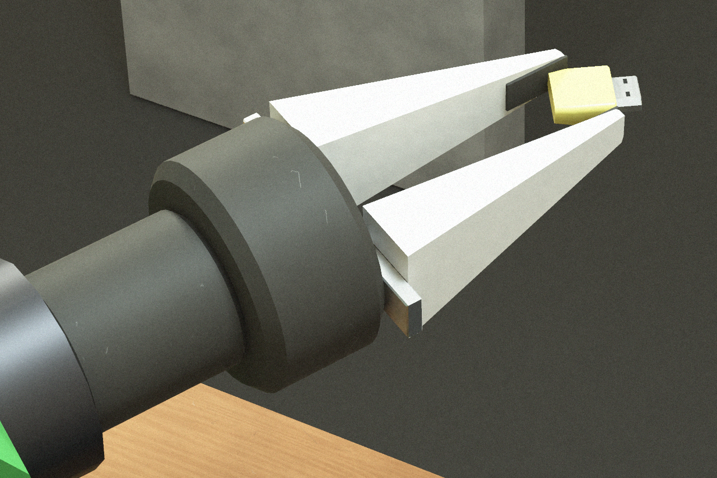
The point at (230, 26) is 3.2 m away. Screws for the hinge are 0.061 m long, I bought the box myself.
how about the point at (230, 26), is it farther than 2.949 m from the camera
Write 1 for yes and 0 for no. 1
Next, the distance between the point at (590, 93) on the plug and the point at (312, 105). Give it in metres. 0.129 m
